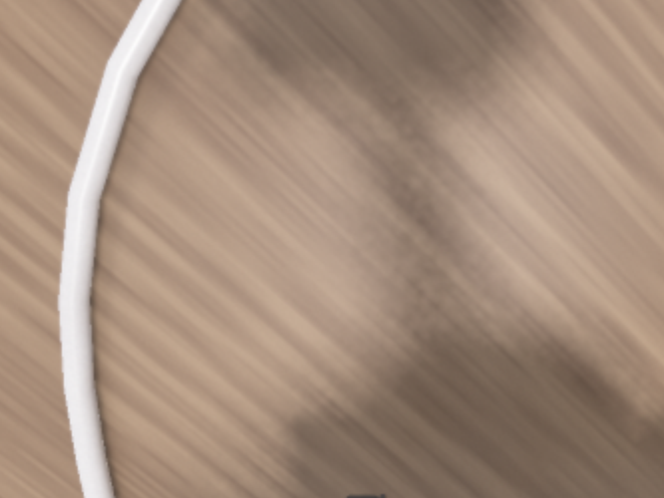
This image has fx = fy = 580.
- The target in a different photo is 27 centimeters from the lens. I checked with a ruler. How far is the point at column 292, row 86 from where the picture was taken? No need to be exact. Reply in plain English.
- Close to 12 centimeters.
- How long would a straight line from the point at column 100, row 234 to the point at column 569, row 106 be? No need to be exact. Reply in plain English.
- Just about 10 centimeters.
